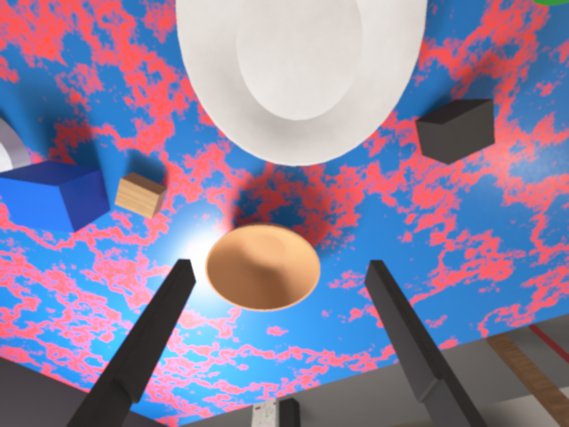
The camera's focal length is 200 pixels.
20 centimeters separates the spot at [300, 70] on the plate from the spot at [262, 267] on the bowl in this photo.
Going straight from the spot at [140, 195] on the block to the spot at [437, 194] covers 28.9 centimeters.
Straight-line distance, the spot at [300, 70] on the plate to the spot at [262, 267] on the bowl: 20 centimeters.
